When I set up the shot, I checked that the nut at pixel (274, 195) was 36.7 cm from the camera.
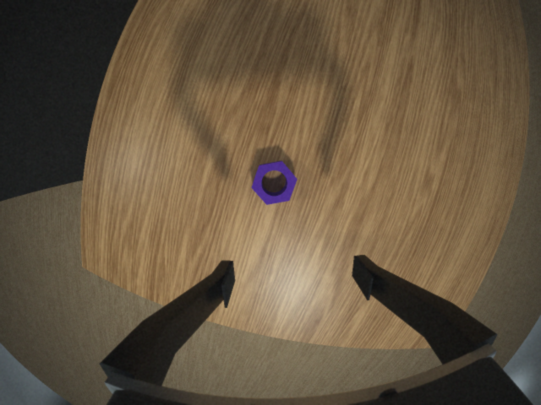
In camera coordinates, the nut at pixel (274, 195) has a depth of 36.7 cm.
